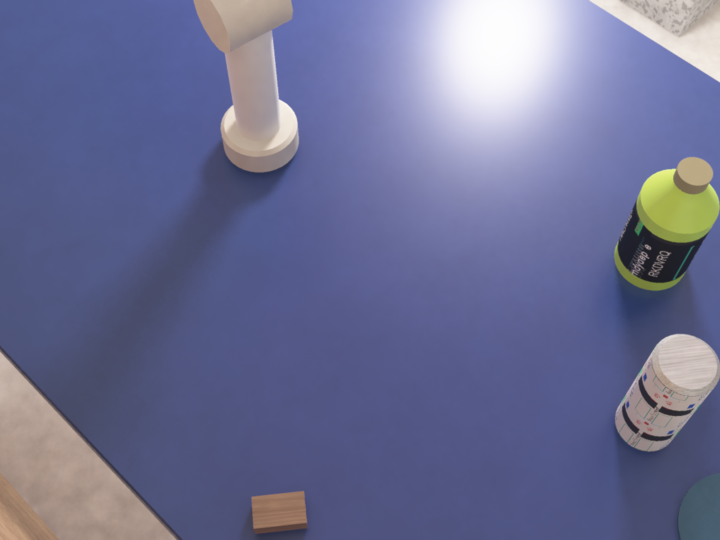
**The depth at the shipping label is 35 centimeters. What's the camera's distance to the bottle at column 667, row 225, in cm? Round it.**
87 centimeters

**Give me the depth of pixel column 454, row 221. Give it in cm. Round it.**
99 centimeters

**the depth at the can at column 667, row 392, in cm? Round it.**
77 centimeters

